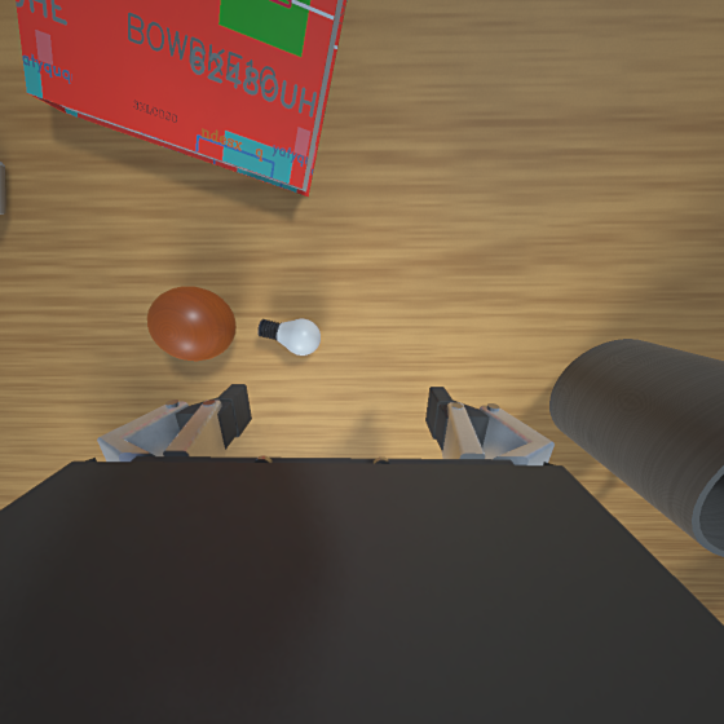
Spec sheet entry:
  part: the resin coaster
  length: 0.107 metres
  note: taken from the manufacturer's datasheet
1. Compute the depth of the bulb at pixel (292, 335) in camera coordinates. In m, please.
~0.147 metres
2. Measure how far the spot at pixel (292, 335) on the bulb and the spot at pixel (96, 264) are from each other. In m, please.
~0.132 metres
